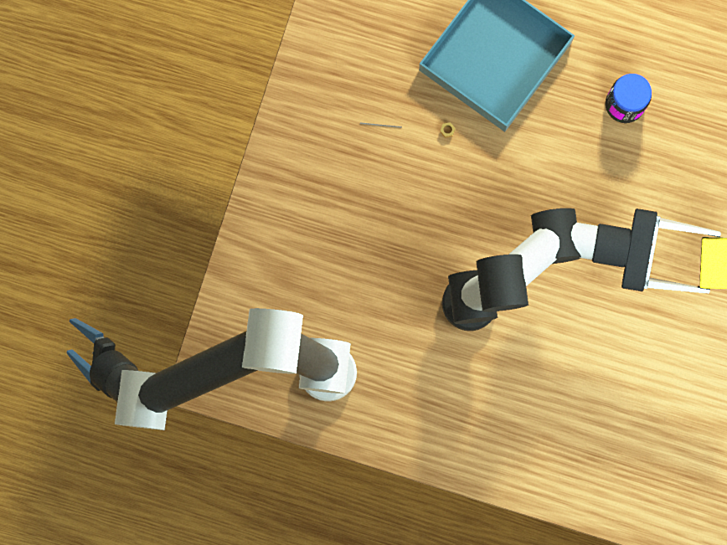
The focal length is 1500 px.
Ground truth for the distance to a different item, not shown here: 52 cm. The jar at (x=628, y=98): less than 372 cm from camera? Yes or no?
Yes.
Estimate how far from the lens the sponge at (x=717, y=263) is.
267 cm.
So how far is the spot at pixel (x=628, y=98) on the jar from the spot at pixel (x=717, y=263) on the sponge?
37 cm.
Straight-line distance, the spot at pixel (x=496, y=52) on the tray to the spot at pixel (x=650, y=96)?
32 cm.
